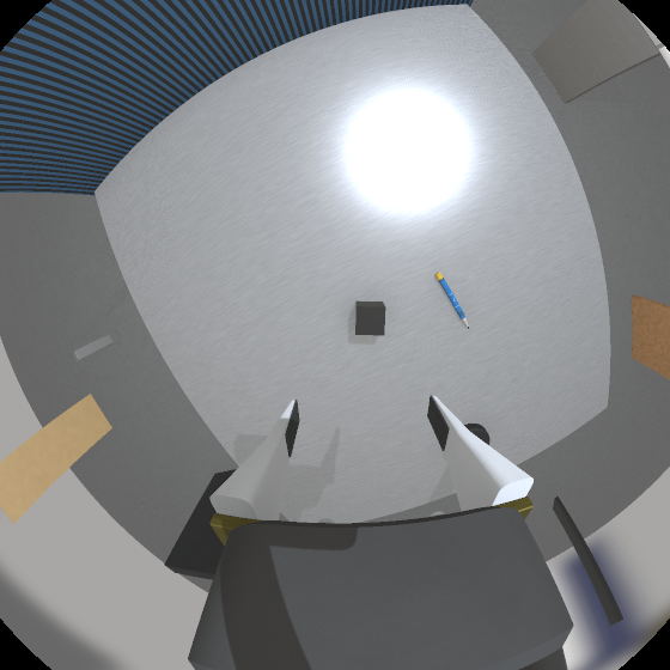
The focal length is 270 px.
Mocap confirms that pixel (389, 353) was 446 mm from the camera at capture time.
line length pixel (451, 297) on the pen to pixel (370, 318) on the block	138 mm.
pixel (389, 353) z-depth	446 mm.
